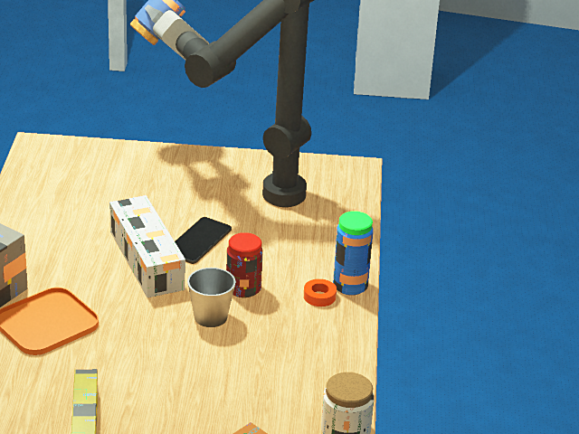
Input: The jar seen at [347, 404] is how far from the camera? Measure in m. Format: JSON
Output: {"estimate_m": 2.41}
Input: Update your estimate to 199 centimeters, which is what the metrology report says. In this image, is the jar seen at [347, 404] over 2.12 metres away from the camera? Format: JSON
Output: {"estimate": false}
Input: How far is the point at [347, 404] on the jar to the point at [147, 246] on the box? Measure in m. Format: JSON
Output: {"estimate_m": 0.46}
